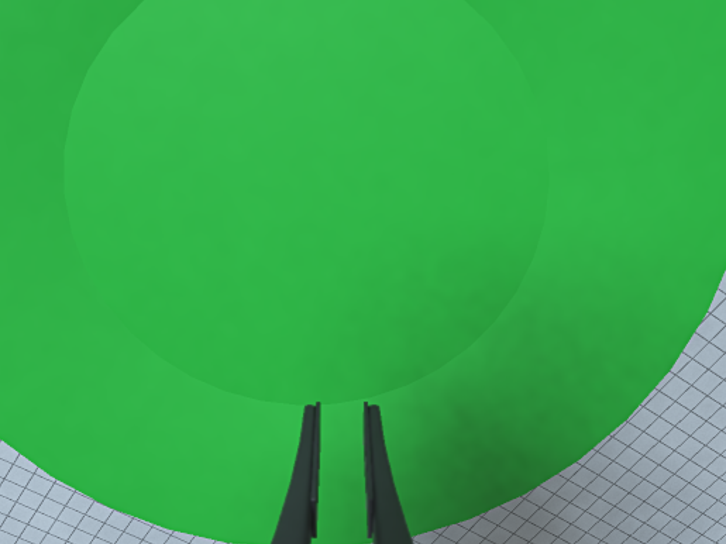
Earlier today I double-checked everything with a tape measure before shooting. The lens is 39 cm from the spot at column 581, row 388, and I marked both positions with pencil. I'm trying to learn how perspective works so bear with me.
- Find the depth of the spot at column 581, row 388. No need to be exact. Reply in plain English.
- From what you told me, 39 cm.
